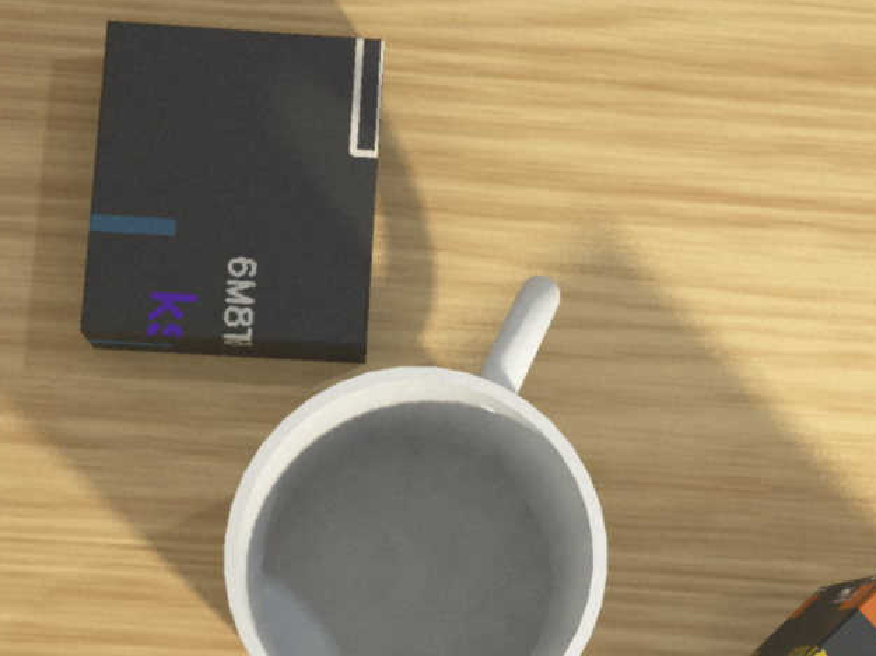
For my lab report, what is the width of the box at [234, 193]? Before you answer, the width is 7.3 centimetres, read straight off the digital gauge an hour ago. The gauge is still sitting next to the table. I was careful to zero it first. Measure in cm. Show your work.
Real span = 7.3 cm, as given
Answer: 7.3 cm
